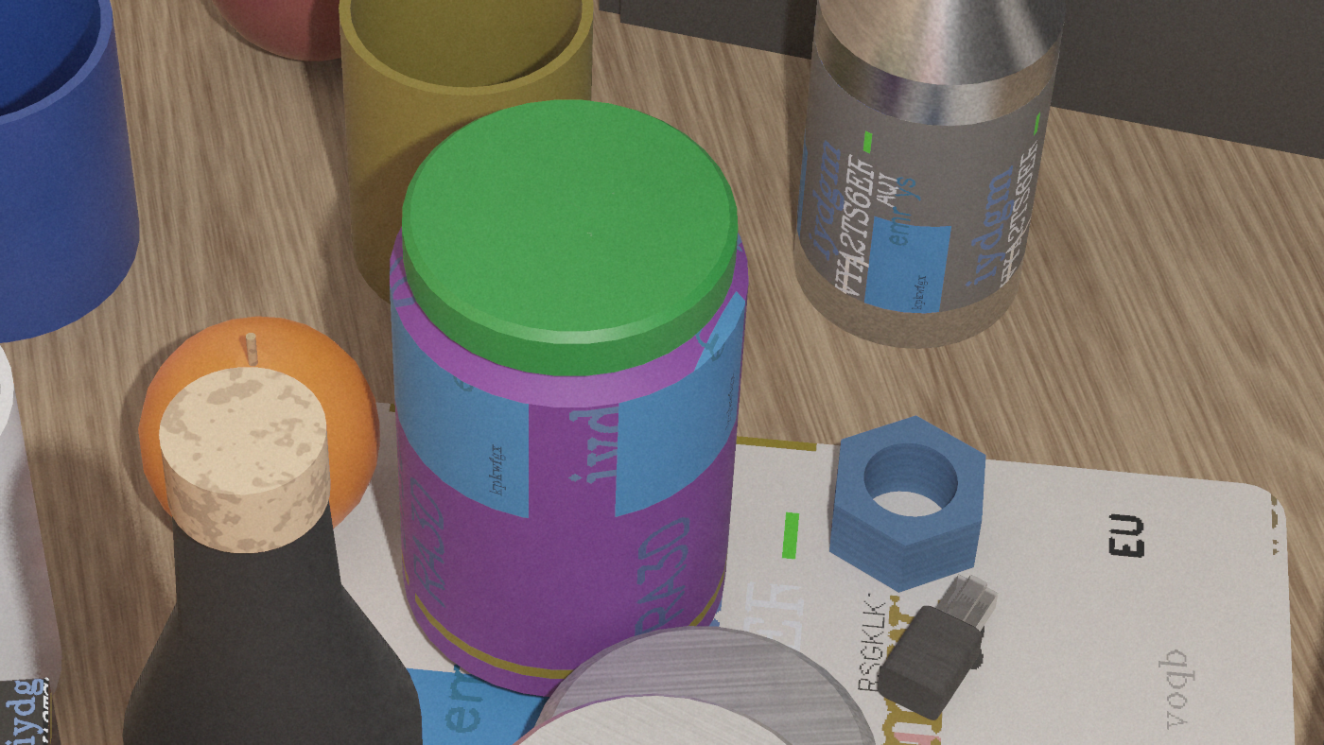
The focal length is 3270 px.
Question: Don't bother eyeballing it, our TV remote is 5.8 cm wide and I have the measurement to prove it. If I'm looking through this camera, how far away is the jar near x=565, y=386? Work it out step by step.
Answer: Physical span: about 8.2 cm
Edge pixels: (394, 398), (739, 398)
Apparent span = 739 - 394 = 345 px
Depth = focal length * physical span / apparent span = 3270 * 8.2 / 345 = 77.7 cm
